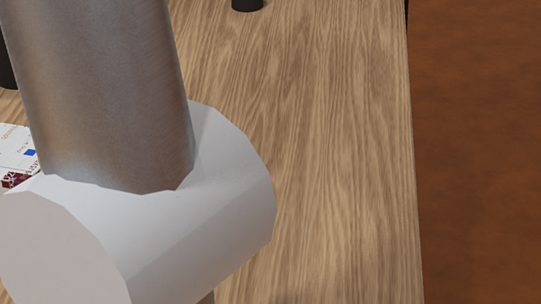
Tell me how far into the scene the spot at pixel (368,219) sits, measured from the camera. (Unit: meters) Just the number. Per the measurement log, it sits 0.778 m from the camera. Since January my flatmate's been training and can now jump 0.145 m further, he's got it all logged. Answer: 0.778
